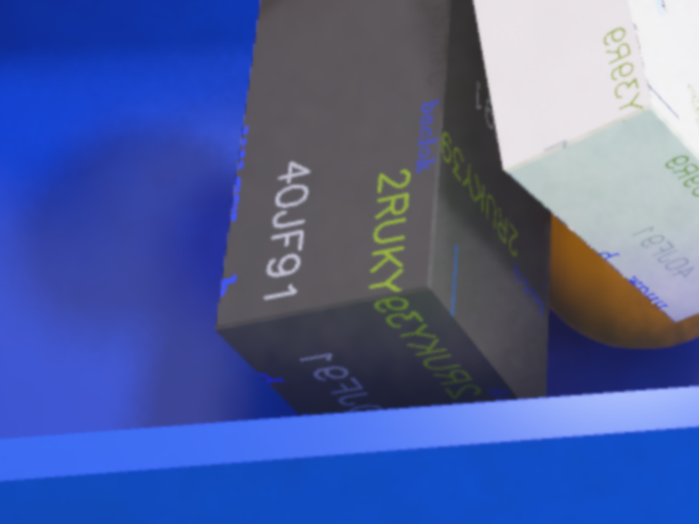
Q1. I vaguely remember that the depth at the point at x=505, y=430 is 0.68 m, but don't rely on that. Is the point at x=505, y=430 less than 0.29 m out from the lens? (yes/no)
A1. No

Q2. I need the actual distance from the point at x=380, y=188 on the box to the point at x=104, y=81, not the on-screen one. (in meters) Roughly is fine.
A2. 0.18

